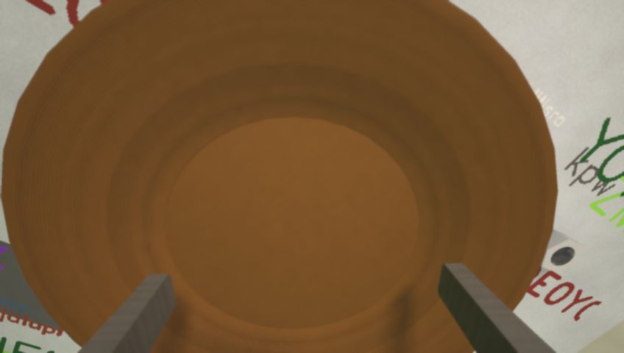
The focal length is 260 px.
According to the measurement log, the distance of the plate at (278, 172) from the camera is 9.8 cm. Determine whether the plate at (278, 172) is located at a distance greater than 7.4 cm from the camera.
Yes.
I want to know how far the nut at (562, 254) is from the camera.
11.9 cm.
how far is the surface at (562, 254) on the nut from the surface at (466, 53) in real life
11.2 cm.
